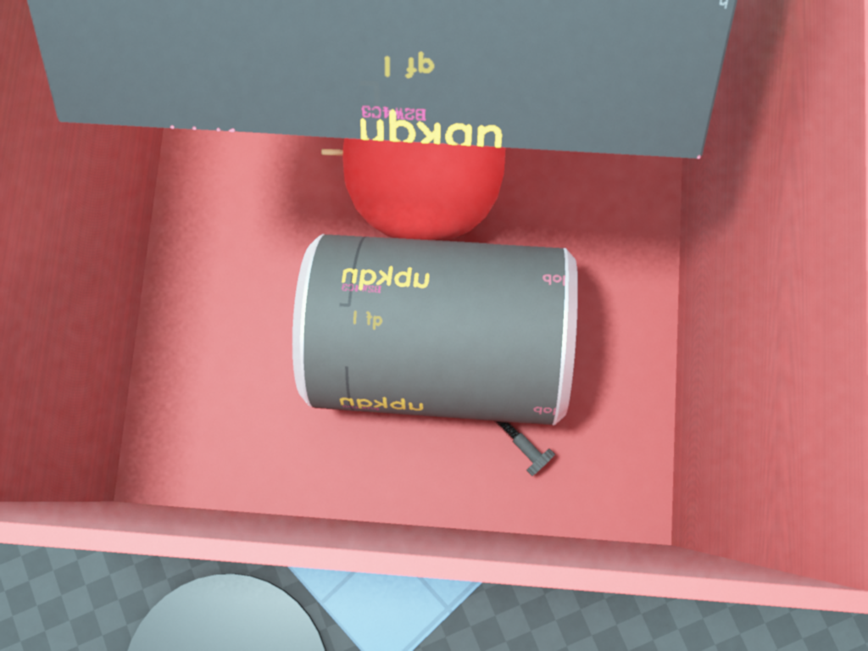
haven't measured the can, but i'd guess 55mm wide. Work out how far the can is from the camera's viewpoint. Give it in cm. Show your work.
Real size: about 7.1 cm
Edge pixels: (429, 415), (439, 240)
Size in pixels = sqrt((439 - 429)^2 + (415 - 240)^2) = 175 px
Focal length: about 940 px
Depth = focal length * real size / size in pixels = 940 * 7.1 / 175 = 38.1 cm
